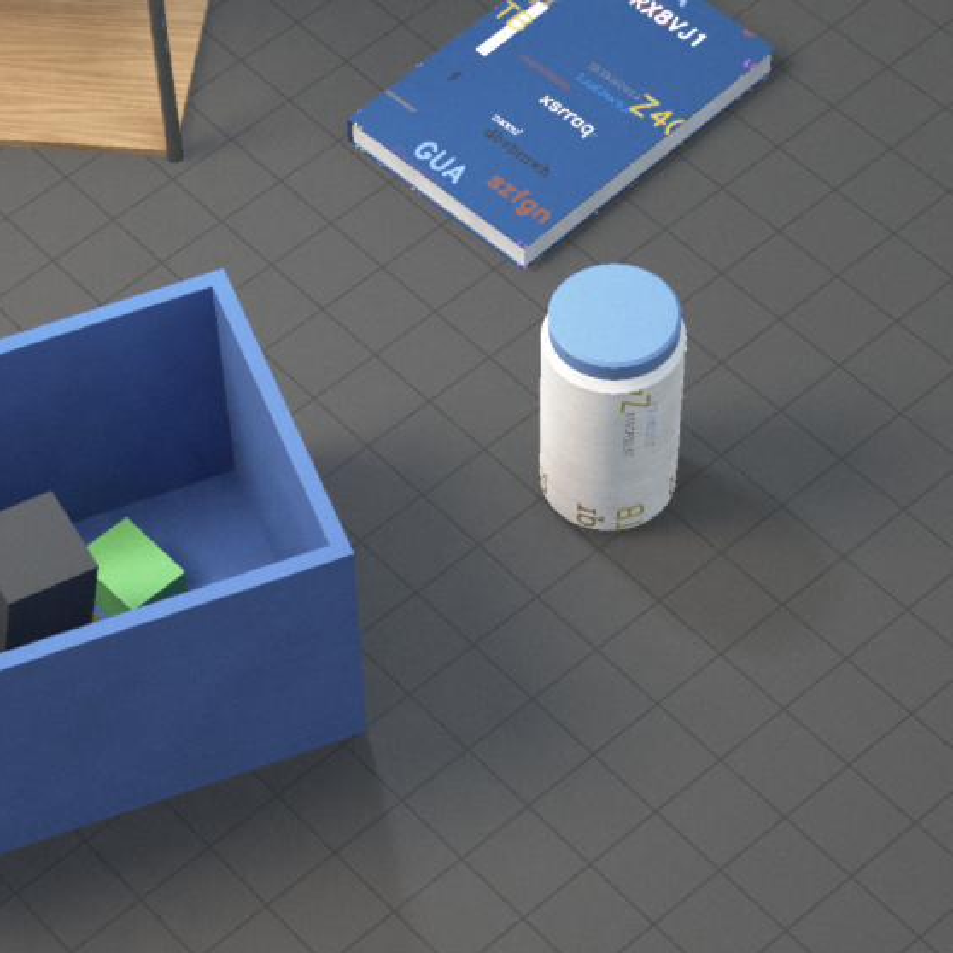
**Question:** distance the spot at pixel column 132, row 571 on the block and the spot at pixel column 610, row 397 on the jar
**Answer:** 0.28 meters

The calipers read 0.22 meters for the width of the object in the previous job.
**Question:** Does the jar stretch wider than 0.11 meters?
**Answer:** no

